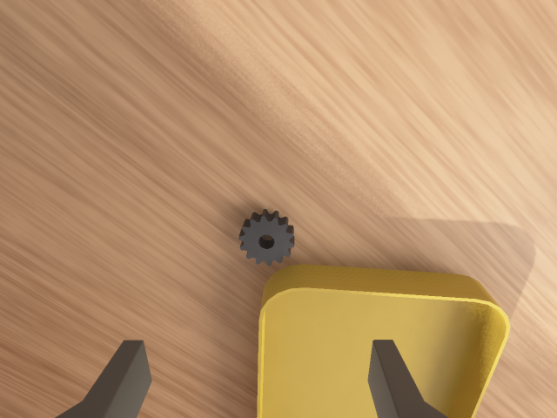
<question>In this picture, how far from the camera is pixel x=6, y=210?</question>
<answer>It's roughly 23.3 centimetres from the lens.</answer>
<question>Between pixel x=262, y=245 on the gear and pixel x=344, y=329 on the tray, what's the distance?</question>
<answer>I get 9.8 centimetres.</answer>
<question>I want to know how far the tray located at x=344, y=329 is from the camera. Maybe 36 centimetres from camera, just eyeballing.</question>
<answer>Around 25.6 centimetres.</answer>
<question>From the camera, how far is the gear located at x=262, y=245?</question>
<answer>22.3 centimetres.</answer>
